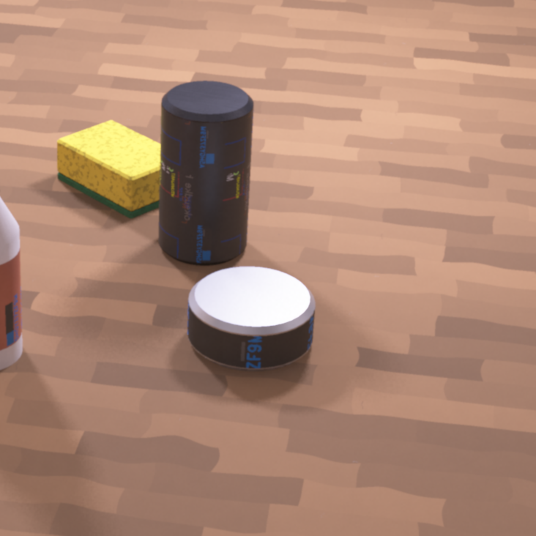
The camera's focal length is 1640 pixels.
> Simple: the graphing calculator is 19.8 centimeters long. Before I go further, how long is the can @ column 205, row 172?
13.4 centimeters
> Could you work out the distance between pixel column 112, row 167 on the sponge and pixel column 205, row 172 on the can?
12.2 centimeters
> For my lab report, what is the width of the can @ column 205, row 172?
6.5 centimeters
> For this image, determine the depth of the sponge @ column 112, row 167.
126 centimeters
